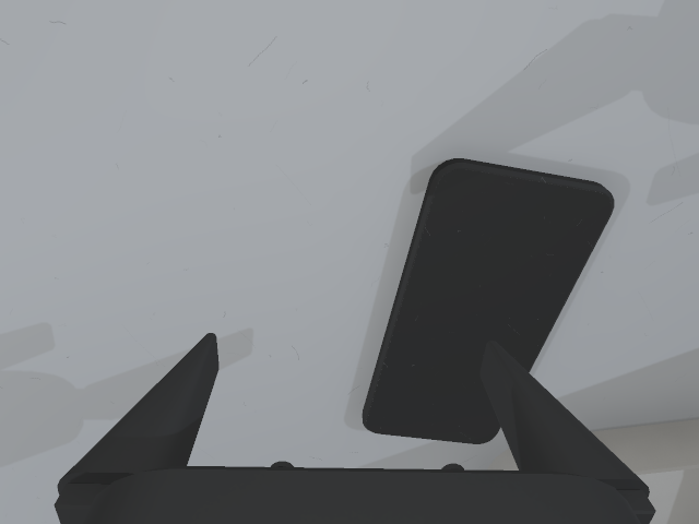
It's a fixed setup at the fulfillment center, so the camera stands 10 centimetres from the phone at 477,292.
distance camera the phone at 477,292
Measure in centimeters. 10 centimetres.
